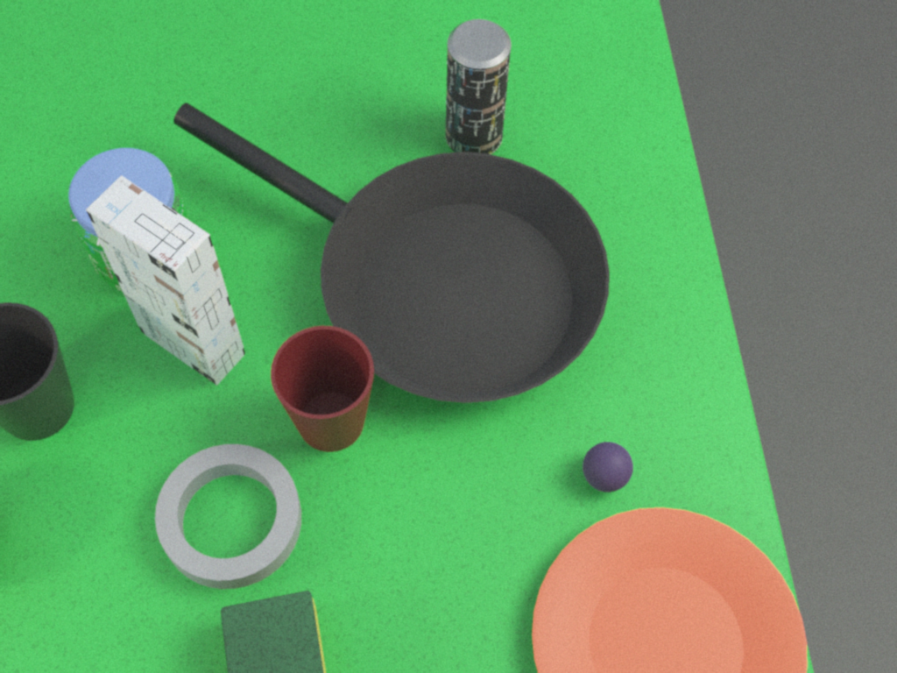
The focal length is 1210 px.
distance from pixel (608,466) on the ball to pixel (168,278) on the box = 14.2 in
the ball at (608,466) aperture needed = 1.5 in
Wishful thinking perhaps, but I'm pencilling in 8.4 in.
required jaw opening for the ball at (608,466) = 1.5 in
